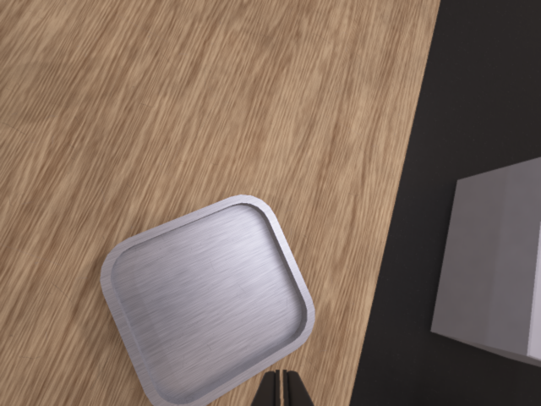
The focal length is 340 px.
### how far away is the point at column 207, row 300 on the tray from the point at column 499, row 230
113.8 cm

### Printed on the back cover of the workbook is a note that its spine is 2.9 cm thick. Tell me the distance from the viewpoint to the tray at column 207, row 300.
27.7 cm

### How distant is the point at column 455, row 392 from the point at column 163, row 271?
133 cm

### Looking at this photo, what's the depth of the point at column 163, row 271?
27.1 cm

